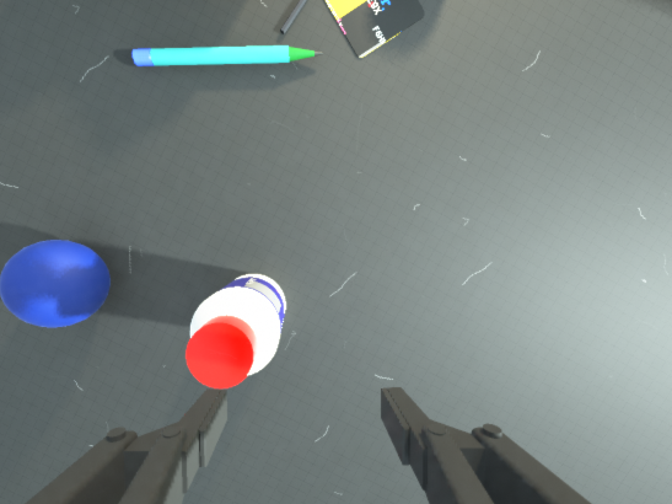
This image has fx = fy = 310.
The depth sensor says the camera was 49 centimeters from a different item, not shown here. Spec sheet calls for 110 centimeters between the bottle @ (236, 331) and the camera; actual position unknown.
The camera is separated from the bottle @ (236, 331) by 13.1 centimeters.
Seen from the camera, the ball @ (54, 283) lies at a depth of 16.2 centimeters.
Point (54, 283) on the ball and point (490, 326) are 29.4 centimeters apart.
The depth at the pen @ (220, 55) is 20.6 centimeters.
